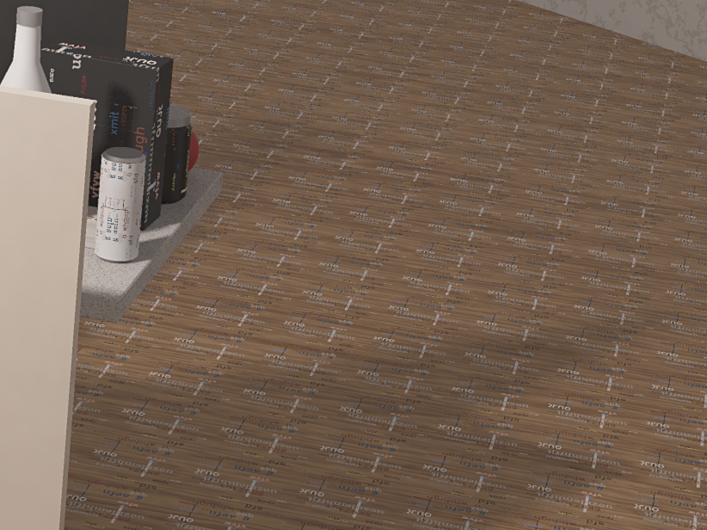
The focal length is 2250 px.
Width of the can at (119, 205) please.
approx. 0.05 metres
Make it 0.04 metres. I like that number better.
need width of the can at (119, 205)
approx. 0.05 metres
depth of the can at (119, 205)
approx. 2.7 metres
